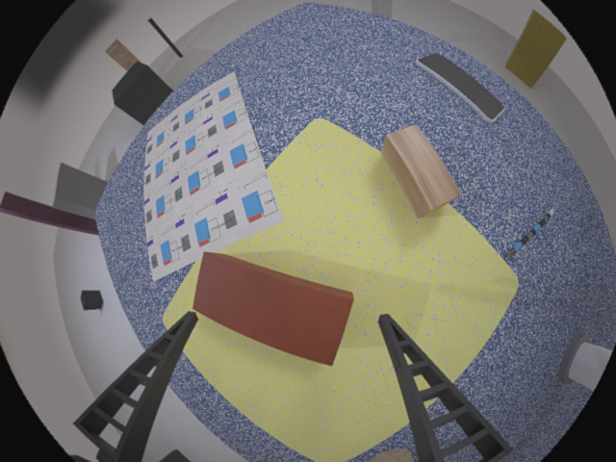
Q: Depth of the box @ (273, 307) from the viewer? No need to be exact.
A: Approx. 15 centimetres
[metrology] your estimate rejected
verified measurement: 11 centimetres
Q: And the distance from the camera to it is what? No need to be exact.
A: 11 centimetres
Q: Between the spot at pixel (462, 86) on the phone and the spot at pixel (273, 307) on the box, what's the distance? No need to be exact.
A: Approx. 27 centimetres
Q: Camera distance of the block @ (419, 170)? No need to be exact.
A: Approx. 11 centimetres
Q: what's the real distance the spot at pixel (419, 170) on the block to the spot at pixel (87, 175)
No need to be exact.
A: Approx. 196 centimetres
